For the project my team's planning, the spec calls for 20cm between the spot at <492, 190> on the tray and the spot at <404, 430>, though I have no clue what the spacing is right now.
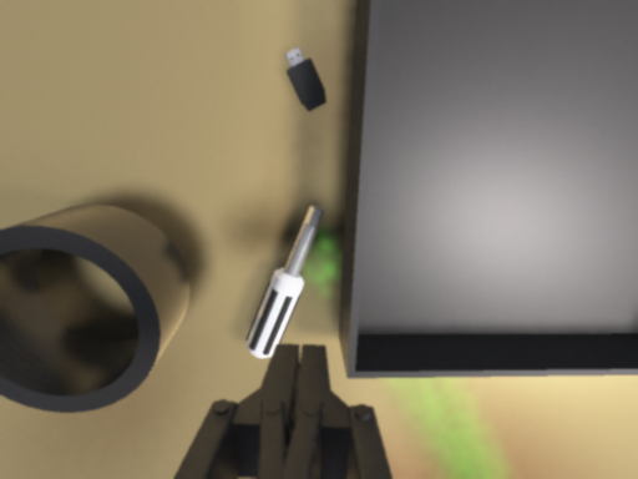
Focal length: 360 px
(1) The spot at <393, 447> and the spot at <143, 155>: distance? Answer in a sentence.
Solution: Taking depth into account, the spot at <393, 447> and the spot at <143, 155> are 25.1cm apart.
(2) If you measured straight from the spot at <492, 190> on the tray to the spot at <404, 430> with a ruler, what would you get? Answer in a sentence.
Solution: The straight-line distance between the spot at <492, 190> on the tray and the spot at <404, 430> is 17.5cm.
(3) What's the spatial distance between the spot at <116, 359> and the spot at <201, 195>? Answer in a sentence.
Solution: The segment joining the spot at <116, 359> and the spot at <201, 195> has a length of 10.4cm.
